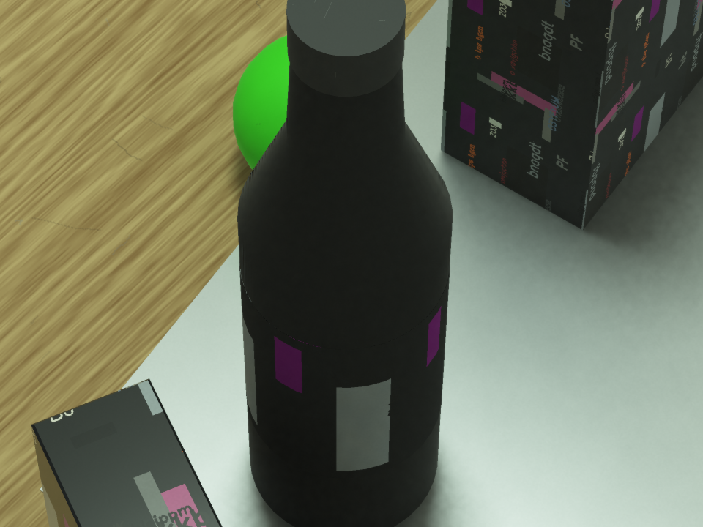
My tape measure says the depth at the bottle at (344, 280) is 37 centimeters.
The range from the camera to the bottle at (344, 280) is 37 centimeters.
